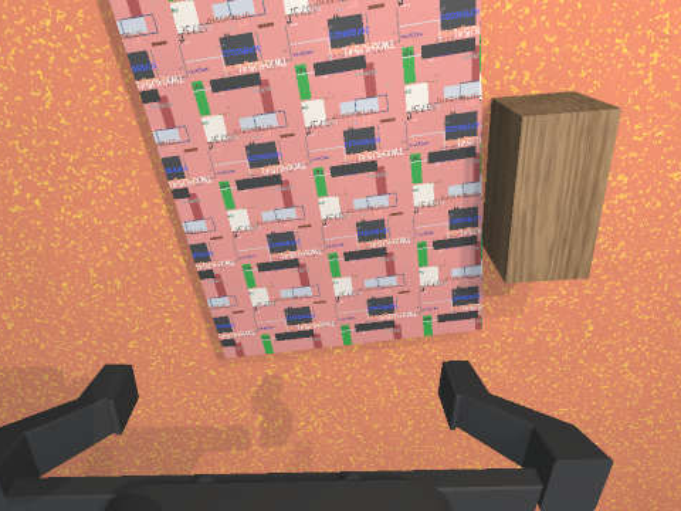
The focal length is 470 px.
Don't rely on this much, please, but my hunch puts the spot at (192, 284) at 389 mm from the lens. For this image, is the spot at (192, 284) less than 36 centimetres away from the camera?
Yes
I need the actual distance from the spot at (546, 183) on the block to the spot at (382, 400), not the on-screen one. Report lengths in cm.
20.1
